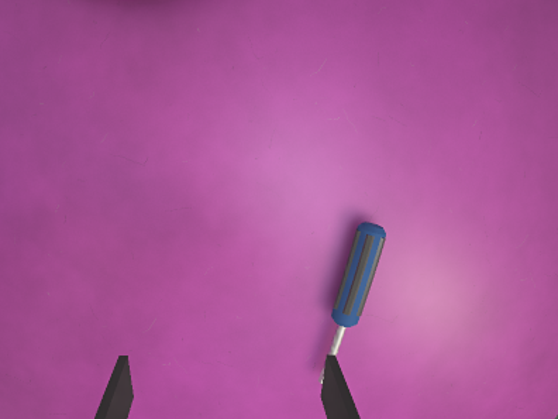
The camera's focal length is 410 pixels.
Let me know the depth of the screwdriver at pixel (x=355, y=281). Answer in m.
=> I'd estimate 0.246 m.
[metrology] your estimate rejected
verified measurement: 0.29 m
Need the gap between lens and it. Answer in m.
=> 0.29 m.
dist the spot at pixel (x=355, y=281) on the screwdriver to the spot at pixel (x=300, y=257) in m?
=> I get 0.045 m.
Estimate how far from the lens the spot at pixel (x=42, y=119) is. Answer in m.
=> It's 0.261 m away.
